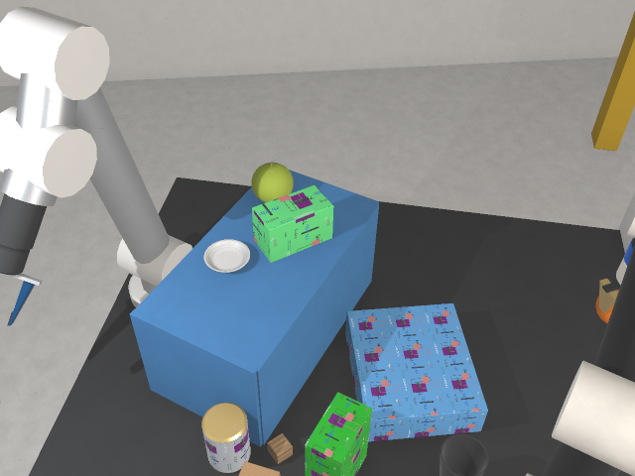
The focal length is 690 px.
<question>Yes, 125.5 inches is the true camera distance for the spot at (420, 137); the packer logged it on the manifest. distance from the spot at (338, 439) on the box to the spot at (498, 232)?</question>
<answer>It comes to 27.5 inches.</answer>
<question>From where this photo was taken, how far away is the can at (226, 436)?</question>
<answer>The depth is 40.1 inches.</answer>
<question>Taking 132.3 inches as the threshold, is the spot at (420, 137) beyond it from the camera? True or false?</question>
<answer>false</answer>
